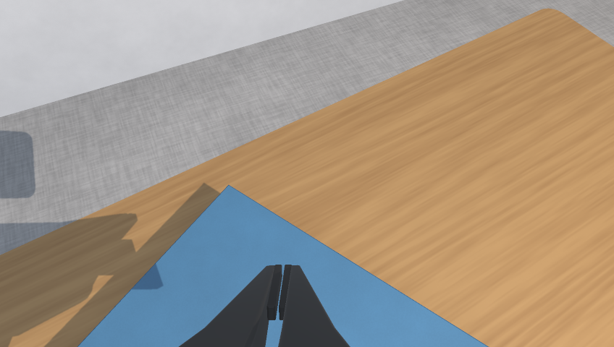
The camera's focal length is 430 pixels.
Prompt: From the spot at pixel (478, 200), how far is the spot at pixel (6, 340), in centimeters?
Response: 33.2

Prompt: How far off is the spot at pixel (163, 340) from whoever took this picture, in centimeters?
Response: 23.3

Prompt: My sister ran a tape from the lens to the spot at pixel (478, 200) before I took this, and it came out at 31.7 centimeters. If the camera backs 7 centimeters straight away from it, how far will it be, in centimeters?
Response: 38.7

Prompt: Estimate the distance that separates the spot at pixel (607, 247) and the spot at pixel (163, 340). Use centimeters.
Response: 29.2

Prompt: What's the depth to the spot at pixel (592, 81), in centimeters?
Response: 38.6

